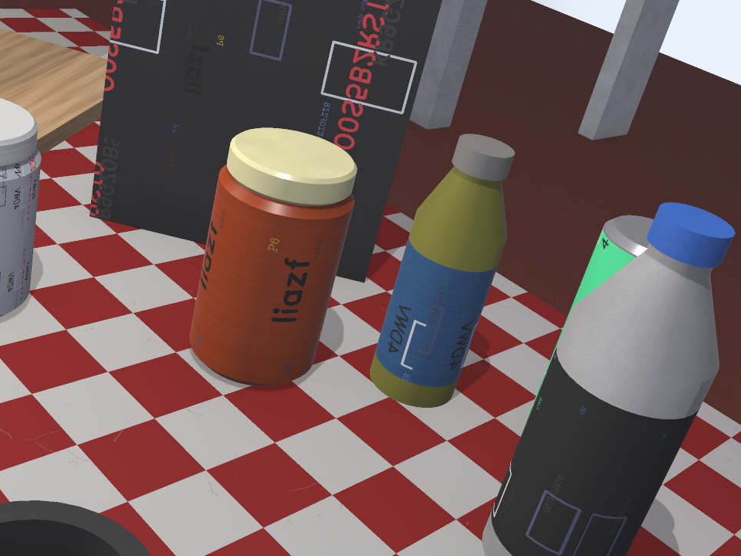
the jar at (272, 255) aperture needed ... 2.7 in
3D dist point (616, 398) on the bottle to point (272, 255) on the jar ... 7.3 in
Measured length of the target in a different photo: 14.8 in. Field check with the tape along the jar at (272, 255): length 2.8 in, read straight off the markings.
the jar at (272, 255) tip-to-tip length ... 2.8 in
